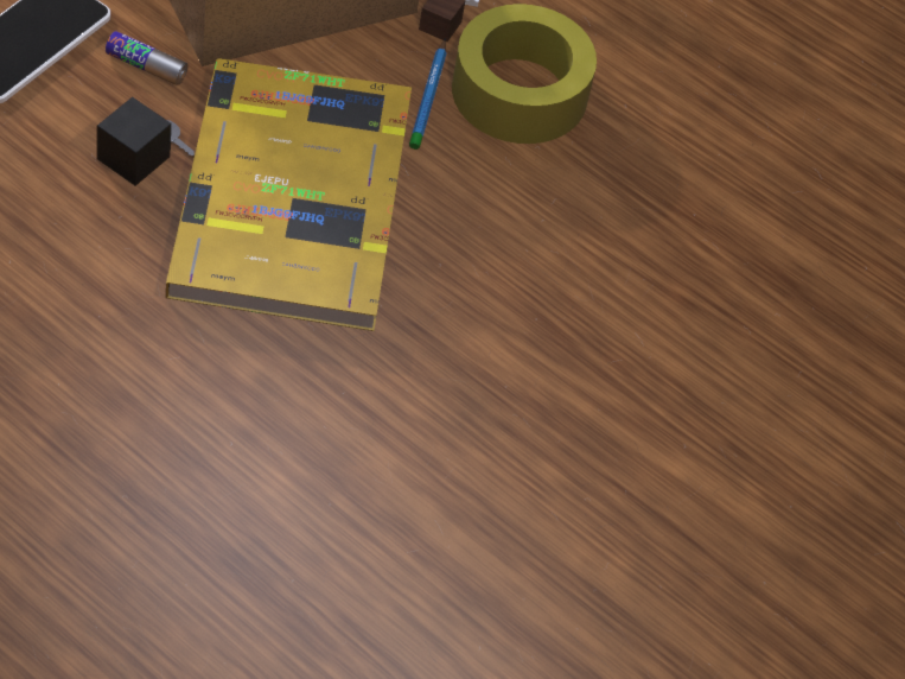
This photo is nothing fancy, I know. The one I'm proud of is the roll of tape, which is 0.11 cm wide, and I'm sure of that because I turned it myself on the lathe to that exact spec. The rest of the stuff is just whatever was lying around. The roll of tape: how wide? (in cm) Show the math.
0.11 cm can't be right, so I'll go by the picture.
Depth ≈ 200.0 cm
Endpoints: (456, 60), (591, 87)
Apparent span = √((591 − 456)² + (87 − 60)²) = 138 px
Focal length ≈ 2420 px
Real span = depth × apparent span / focal length = 200.0 × 138 / 2420 = 11.4 cm
